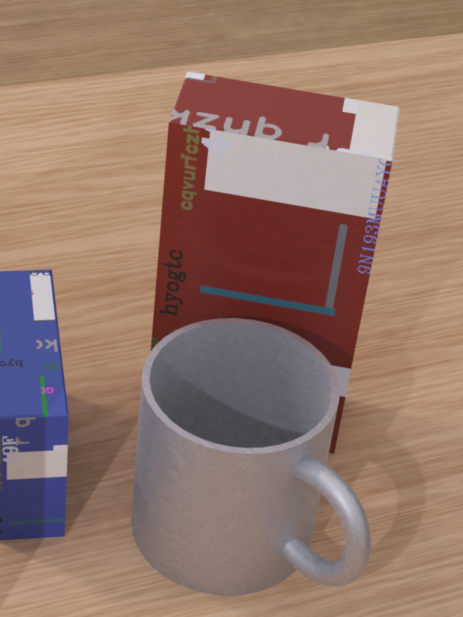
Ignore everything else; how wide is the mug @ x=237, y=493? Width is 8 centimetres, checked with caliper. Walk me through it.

Actual size ~ 8.0 cm (your figure)
There's nothing to calculate: the width is 8.0 cm.
